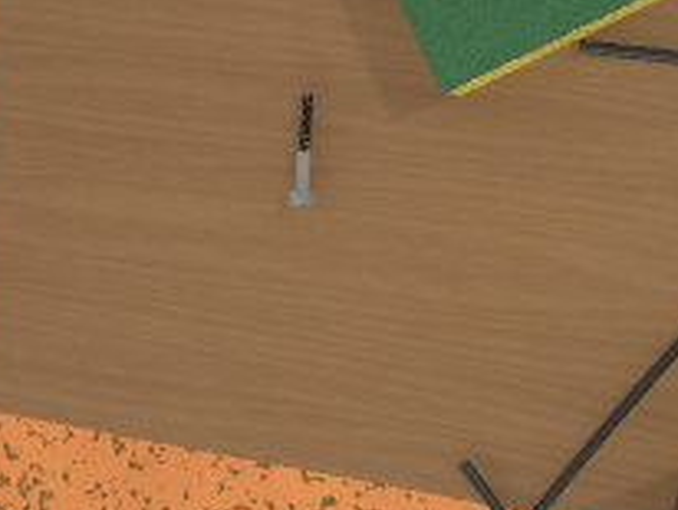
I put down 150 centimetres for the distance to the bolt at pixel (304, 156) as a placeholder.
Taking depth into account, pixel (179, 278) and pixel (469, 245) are 12 centimetres apart.
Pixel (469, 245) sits 42 centimetres from the camera.
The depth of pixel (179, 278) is 46 centimetres.
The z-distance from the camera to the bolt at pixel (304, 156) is 43 centimetres.
